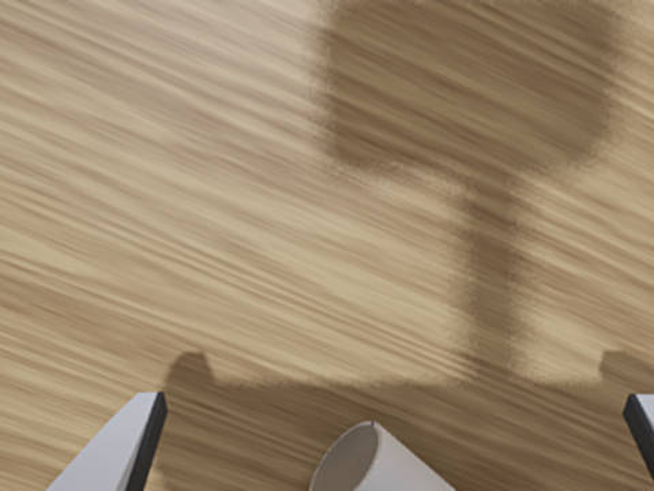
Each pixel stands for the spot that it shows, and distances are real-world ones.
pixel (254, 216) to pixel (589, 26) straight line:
8.4 cm
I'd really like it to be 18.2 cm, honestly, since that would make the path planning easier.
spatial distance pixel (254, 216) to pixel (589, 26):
8.4 cm
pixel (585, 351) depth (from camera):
15.9 cm
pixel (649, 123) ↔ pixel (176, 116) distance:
10.5 cm
